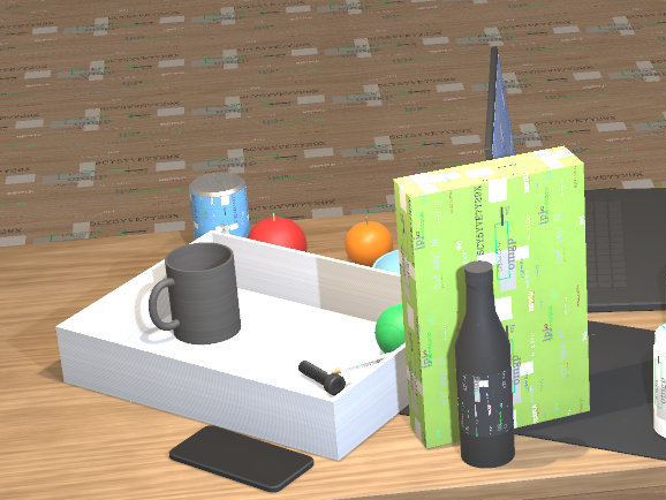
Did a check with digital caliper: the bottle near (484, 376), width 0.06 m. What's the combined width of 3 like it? 0.18 m
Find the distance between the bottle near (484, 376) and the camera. ~2.44 m
